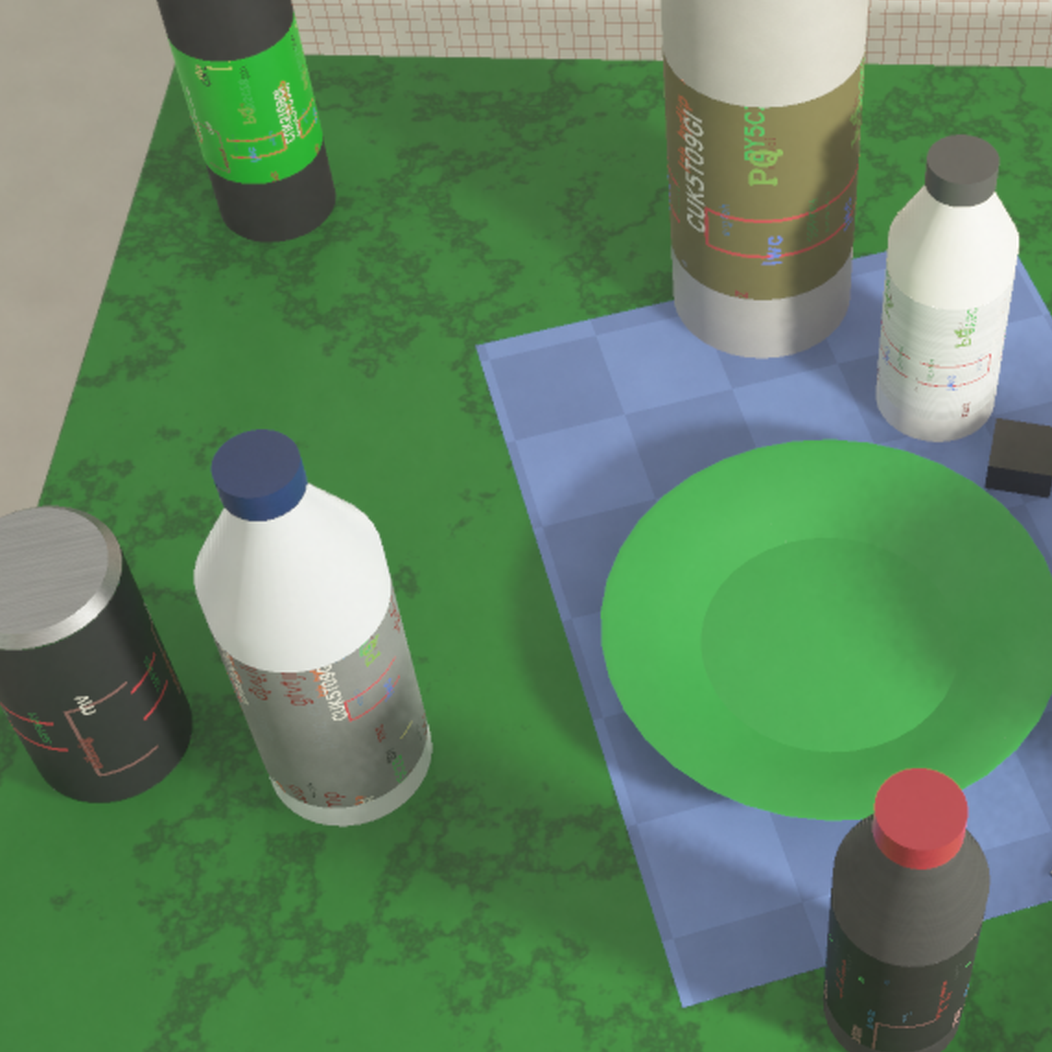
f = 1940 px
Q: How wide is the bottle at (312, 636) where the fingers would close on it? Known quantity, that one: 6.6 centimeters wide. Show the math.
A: Actual size ≈ 6.6 cm, as given
There's nothing to calculate: the width is 6.6 cm.
